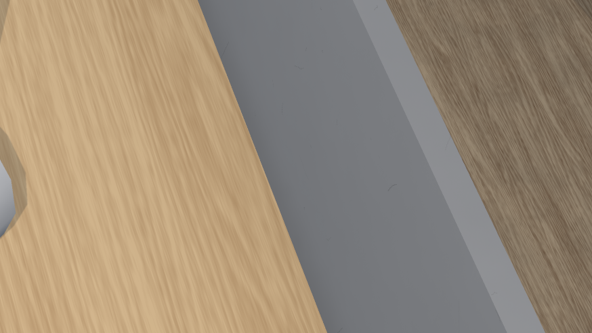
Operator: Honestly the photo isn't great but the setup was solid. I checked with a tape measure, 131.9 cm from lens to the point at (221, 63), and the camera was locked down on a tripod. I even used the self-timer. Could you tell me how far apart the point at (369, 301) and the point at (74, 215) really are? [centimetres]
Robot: Approximately 25.3 cm
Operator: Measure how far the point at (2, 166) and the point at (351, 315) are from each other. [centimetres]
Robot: Approximately 30.7 cm
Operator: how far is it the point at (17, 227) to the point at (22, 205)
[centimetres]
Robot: Approximately 2.1 cm
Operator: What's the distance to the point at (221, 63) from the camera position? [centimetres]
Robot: 131.9 cm
